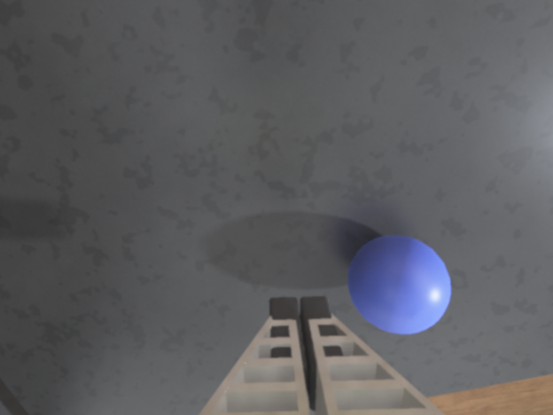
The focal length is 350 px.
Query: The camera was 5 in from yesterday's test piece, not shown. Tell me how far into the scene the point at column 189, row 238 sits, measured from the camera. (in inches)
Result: 6.7 in.
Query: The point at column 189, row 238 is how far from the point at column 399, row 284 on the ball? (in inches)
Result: 3.8 in.
